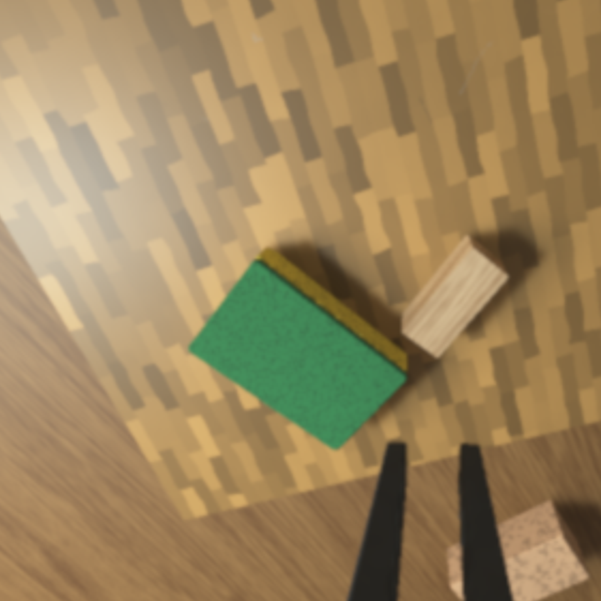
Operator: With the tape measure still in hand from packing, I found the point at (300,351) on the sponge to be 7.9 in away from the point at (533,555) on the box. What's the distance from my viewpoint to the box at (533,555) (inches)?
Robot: 13.1
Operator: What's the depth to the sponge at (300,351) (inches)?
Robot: 12.5
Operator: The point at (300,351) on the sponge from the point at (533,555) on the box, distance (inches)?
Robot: 7.9
